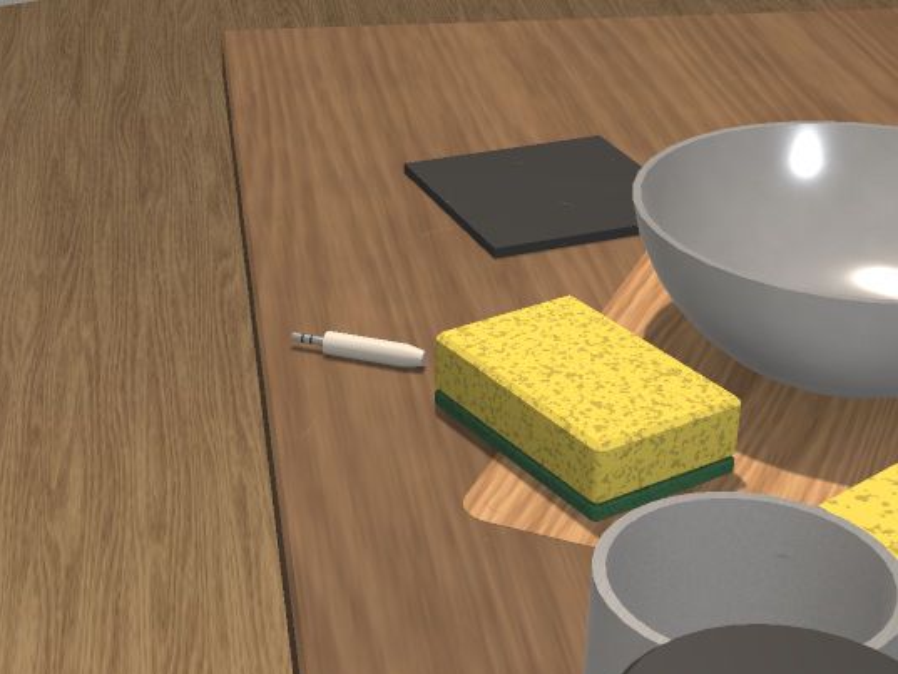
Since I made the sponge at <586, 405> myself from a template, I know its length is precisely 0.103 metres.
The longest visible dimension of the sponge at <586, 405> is 0.103 metres.
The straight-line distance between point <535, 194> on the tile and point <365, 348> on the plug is 0.169 metres.
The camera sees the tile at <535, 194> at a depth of 0.816 metres.
